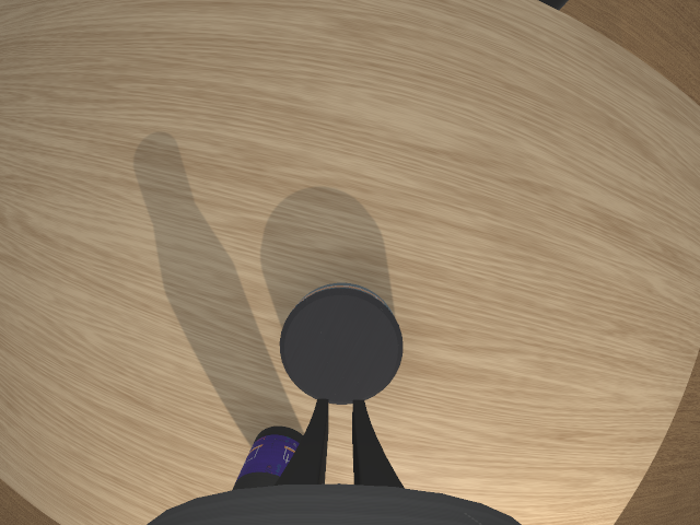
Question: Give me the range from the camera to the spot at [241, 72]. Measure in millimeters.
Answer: Approximately 252 mm

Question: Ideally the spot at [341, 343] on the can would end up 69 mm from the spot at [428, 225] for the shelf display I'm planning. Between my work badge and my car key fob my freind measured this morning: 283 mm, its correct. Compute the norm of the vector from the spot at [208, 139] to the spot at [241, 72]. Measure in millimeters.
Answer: Approximately 62 mm

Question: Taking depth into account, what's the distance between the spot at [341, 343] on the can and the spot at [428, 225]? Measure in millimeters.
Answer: Approximately 108 mm

